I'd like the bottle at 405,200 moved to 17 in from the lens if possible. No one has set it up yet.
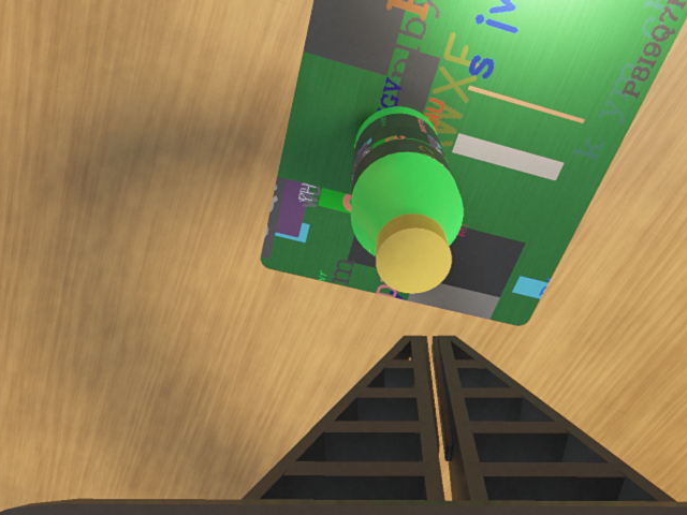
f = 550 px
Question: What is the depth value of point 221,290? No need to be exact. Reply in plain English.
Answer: I'd estimate 15 in.

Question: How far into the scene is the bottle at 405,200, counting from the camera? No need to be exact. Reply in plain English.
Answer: Somewhere near 9 in.

